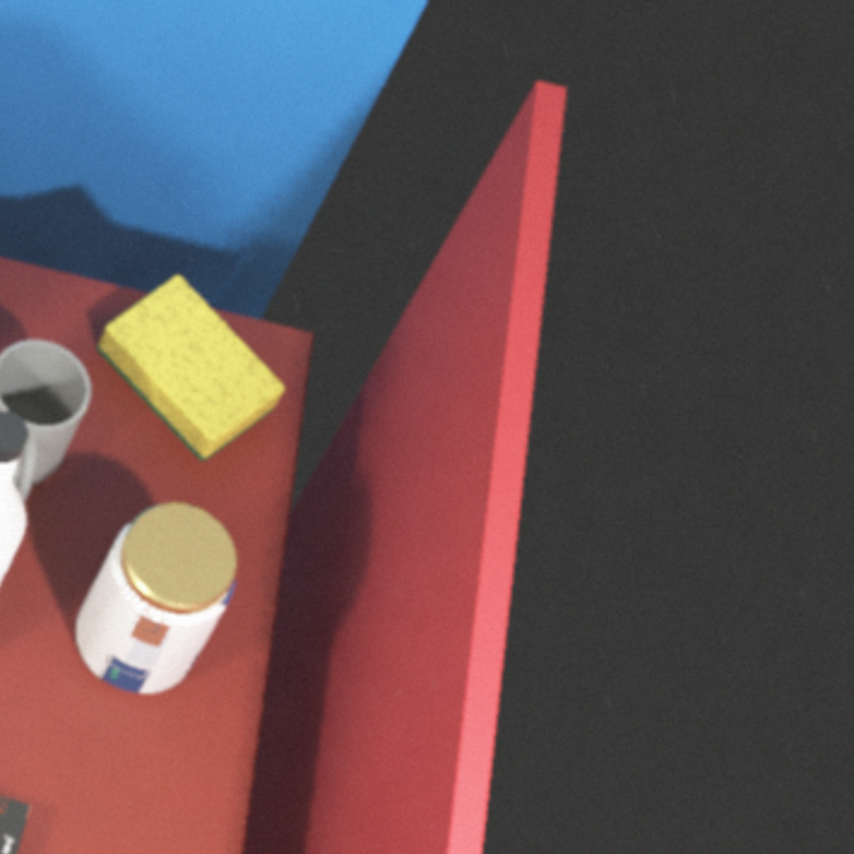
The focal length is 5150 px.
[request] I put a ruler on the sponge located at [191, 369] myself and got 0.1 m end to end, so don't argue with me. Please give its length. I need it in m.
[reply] 0.1 m
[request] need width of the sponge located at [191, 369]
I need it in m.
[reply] 0.07 m
